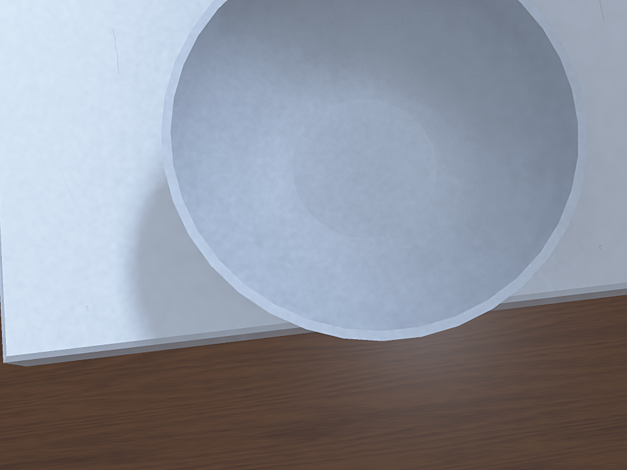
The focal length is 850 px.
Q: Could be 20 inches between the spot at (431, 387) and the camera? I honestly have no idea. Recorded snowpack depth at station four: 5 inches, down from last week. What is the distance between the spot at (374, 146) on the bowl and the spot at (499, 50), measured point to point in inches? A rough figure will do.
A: 2 inches.
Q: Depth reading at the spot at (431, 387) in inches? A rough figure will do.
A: 37 inches.
